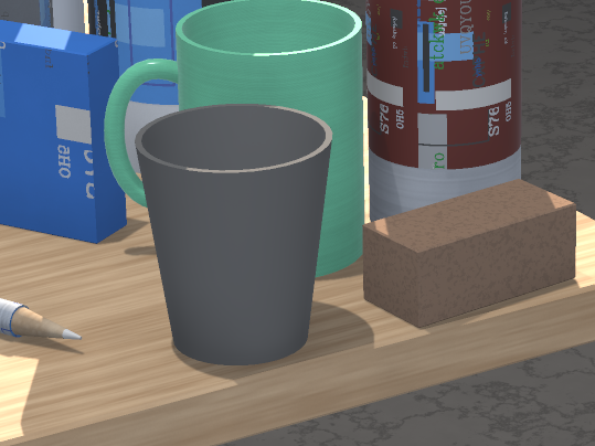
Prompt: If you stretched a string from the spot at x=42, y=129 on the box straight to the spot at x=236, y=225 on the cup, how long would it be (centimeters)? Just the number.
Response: 20

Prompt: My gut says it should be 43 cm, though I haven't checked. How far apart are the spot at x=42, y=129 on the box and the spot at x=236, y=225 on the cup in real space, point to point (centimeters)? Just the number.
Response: 20

